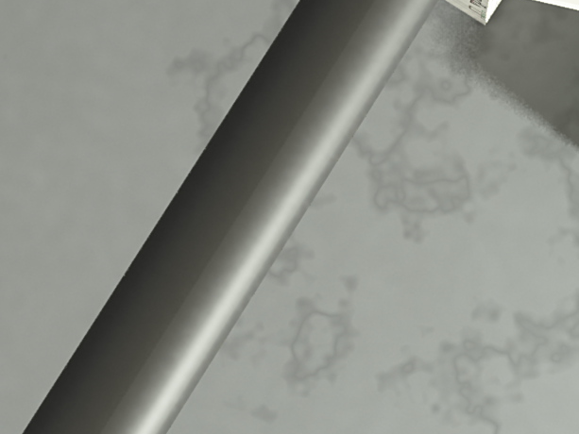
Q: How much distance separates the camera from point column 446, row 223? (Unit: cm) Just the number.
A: 216
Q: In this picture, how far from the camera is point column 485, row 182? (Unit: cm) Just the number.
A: 217
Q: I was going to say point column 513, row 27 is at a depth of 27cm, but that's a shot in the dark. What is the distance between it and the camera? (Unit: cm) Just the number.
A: 218
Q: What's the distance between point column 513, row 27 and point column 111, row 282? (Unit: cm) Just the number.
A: 23
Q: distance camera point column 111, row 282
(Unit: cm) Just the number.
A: 216
